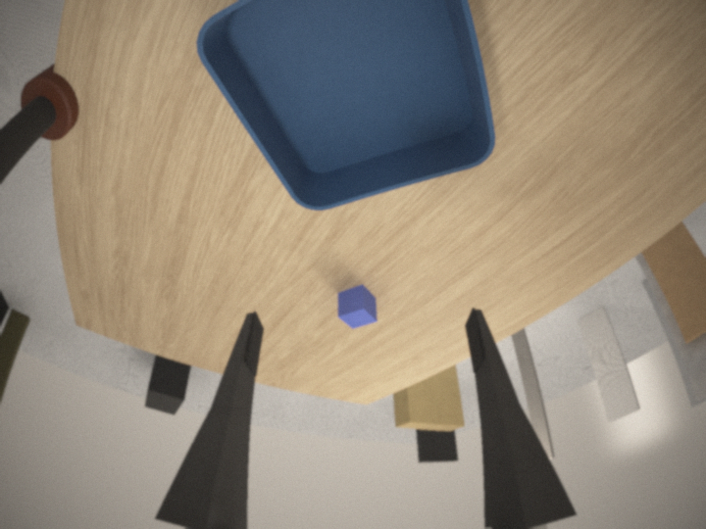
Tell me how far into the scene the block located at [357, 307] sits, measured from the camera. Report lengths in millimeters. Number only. 548
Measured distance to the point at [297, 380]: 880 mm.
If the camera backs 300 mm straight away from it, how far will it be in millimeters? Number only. 1180
